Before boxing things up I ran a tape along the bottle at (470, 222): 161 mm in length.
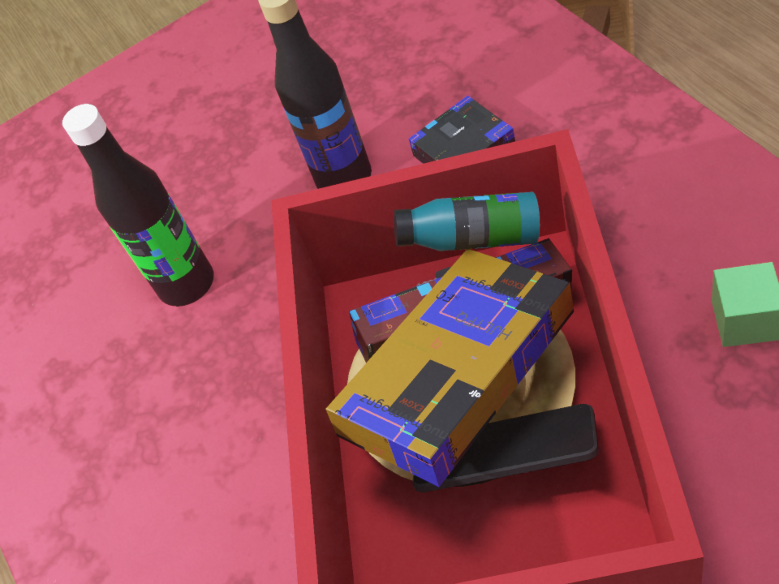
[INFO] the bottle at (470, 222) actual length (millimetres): 161
